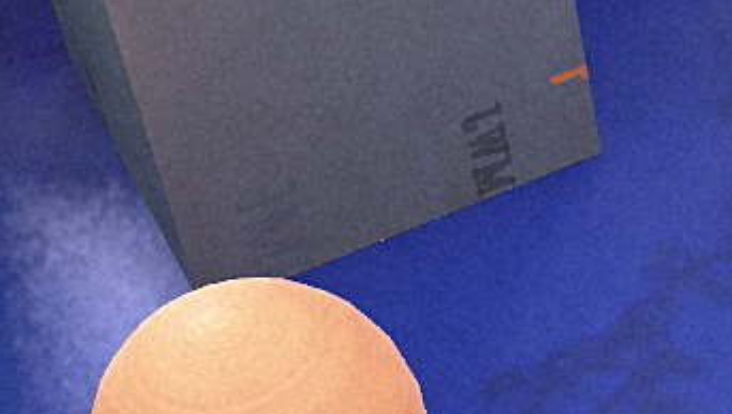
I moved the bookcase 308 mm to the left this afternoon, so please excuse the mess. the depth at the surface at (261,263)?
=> It's about 373 mm away.
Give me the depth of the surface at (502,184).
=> Maybe 381 mm.
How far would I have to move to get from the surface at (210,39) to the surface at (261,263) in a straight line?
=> About 40 mm, straight-line.
